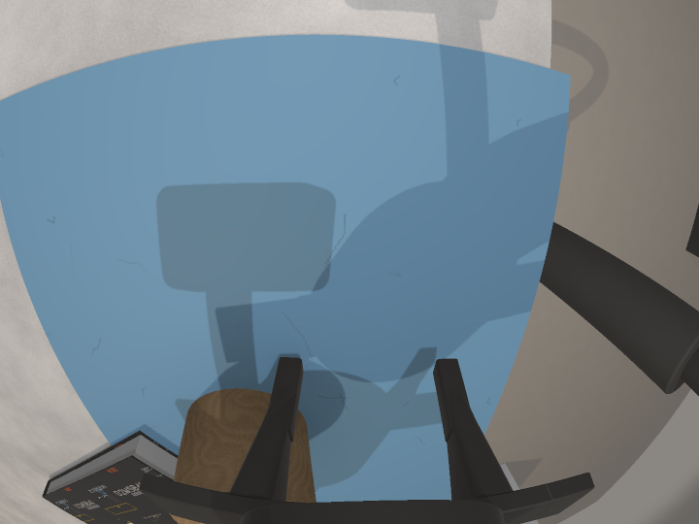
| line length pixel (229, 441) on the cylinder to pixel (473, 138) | 135 mm |
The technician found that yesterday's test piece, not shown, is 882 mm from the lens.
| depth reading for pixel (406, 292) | 123 mm |
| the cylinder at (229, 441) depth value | 105 mm |
